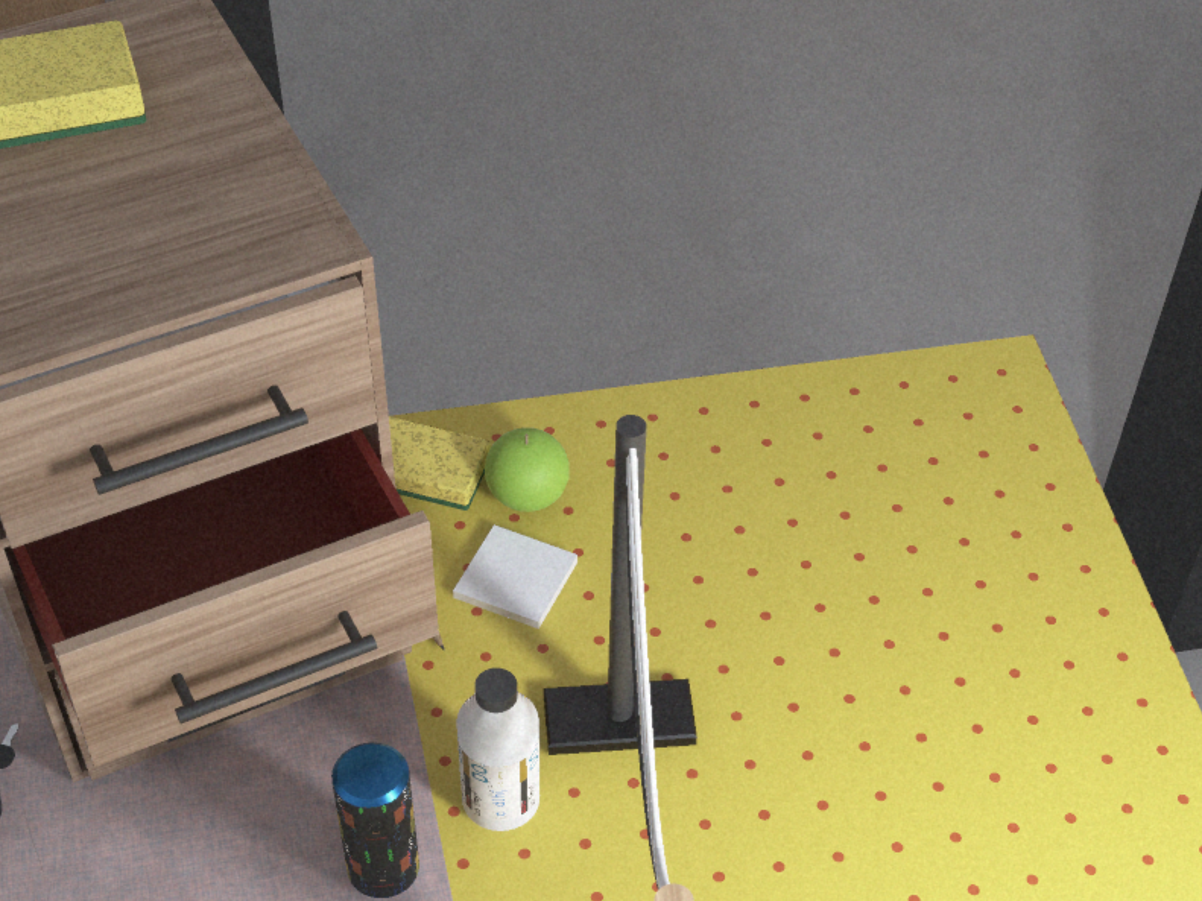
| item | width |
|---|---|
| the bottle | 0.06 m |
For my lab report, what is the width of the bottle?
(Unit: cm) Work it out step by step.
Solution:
True span = 6.0 cm (as stated)
So the width is 6.0 cm.
